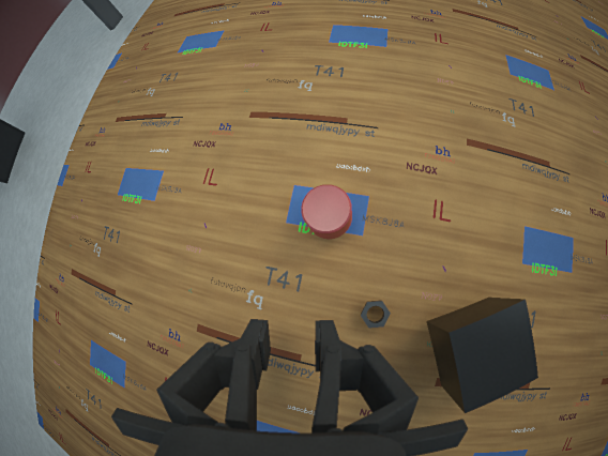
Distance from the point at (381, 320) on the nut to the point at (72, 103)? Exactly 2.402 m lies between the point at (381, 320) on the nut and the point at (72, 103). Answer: I get 2.402 m.
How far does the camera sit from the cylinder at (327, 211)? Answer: The depth is 0.174 m.
